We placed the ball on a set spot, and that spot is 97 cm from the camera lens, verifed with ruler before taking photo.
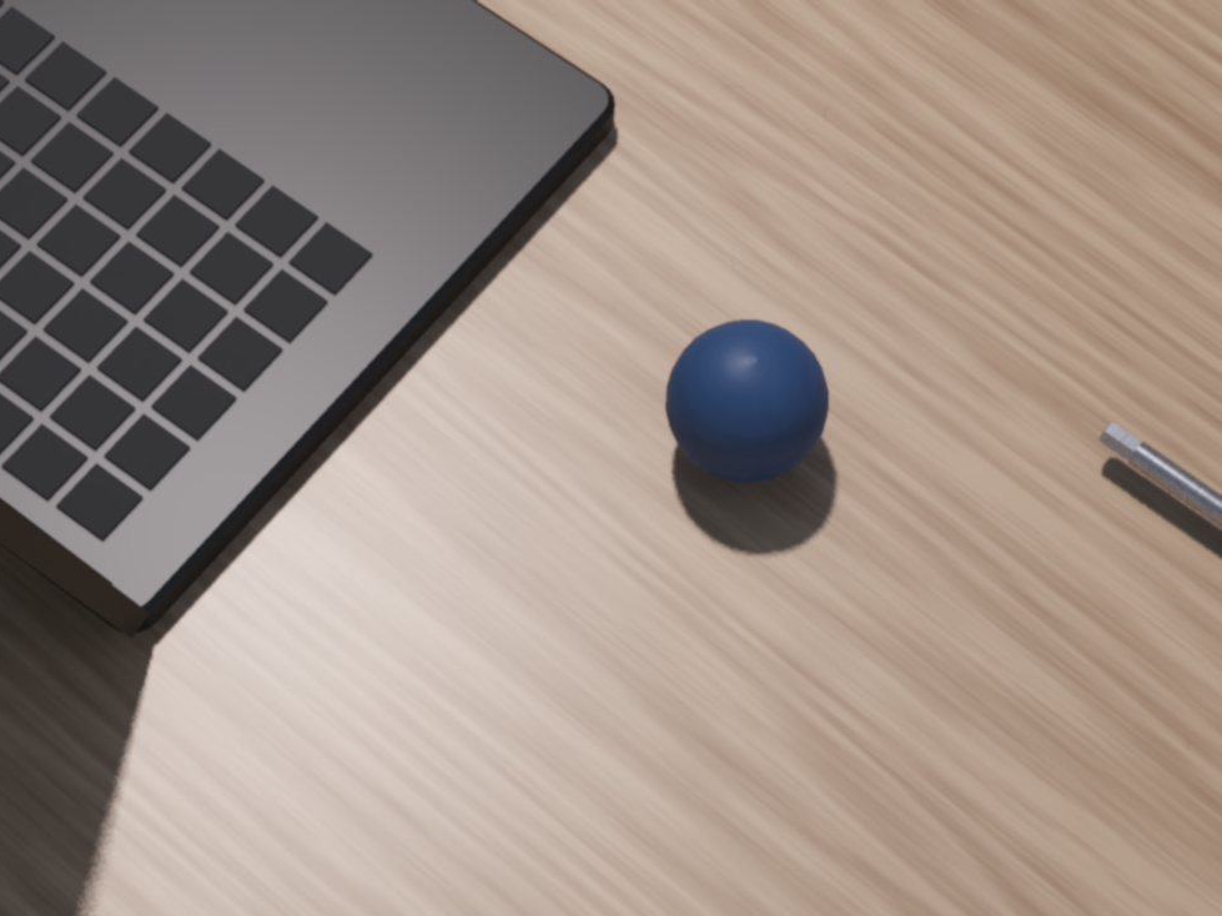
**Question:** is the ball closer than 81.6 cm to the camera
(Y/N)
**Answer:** N

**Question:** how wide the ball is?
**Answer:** about 4.3 cm

